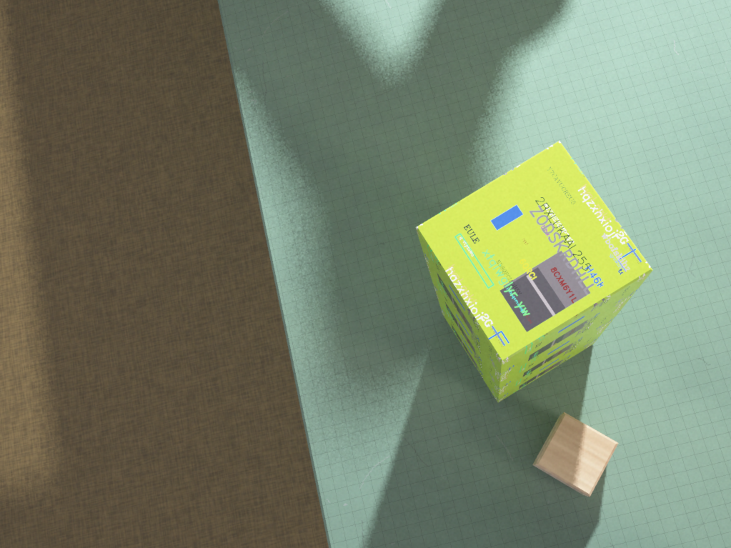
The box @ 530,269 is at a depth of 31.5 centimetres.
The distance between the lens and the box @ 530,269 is 31.5 centimetres.
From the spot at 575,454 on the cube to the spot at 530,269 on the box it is 17.4 centimetres.
